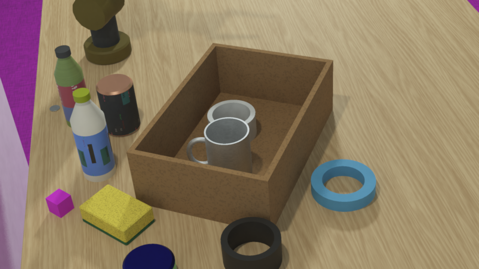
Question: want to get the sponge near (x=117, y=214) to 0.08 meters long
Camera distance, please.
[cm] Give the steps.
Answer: Actual span: about 11.7 cm
Edge pixels: (90, 198), (145, 229)
Span in the image = sqrt((145 - 90)^2 + (229 - 198)^2) = 63 px
Focal length: about 740 px
Depth = focal length * actual span / span in the image = 740 * 11.7 / 63 = 137.4 cm
